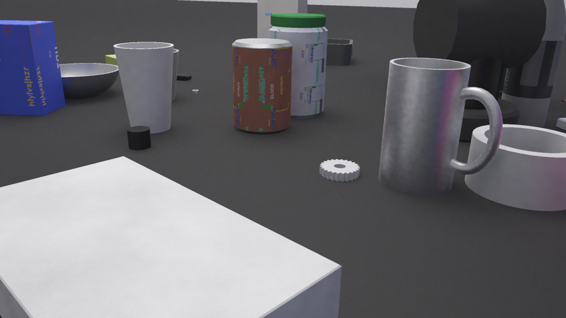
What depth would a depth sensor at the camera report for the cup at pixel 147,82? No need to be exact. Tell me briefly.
21 inches.
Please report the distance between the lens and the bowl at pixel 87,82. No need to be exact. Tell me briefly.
Somewhere near 28 inches.
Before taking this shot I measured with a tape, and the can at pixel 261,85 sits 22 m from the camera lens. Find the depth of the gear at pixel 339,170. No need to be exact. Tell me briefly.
The depth is 18 inches.
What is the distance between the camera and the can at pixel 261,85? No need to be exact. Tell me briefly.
About 22 inches, going by the photo. Is 22 m a typo?
